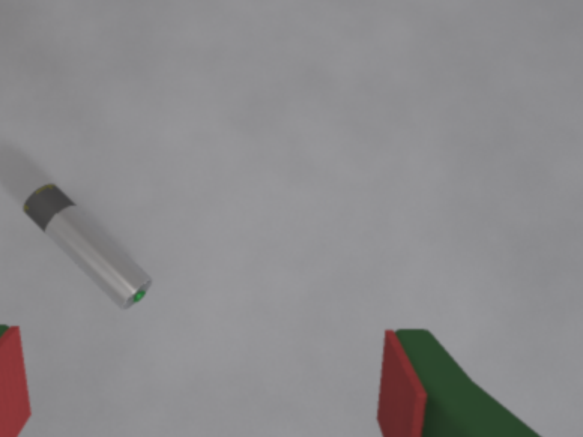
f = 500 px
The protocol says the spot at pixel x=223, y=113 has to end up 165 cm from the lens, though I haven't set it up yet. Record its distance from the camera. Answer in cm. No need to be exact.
20
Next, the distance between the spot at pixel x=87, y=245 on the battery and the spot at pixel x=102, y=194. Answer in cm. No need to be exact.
3
